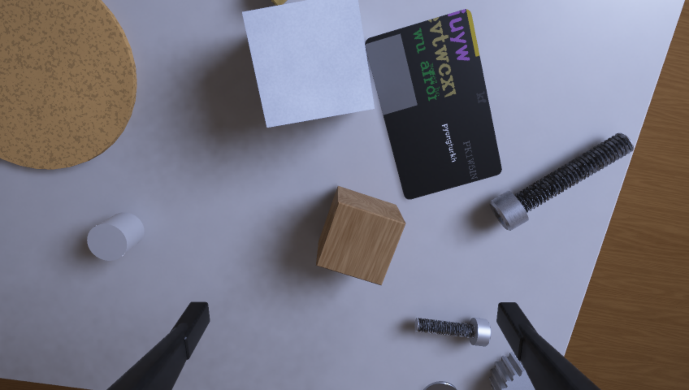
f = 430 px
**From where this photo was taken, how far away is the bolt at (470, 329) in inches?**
About 9.5 in

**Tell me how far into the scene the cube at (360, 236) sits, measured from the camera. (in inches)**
About 7.9 in

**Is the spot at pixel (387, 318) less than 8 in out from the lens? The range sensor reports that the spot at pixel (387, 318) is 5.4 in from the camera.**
Yep

